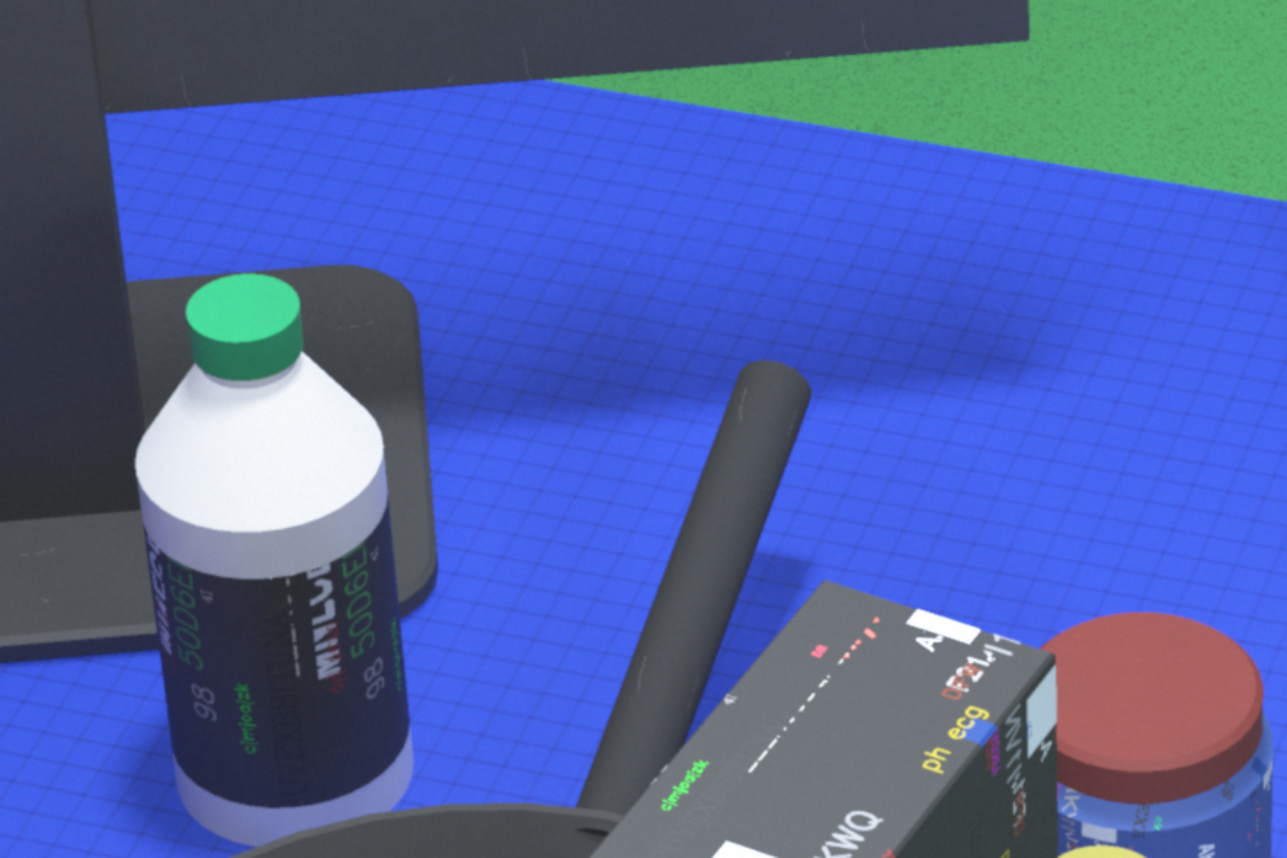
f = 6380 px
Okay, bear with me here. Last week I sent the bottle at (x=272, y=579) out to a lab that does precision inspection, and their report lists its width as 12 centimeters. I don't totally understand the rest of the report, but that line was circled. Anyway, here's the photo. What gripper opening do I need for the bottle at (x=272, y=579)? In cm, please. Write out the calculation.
Actual size ~ 12.0 cm (given)
No estimate is needed, so the answer is 12.0 cm.
